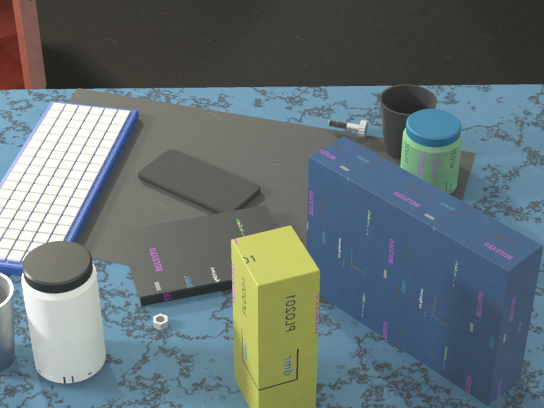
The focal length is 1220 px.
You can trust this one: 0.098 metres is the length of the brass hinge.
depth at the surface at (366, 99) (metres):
1.78
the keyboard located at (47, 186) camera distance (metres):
1.59
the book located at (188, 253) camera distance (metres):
1.48
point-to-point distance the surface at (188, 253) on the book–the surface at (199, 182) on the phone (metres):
0.15
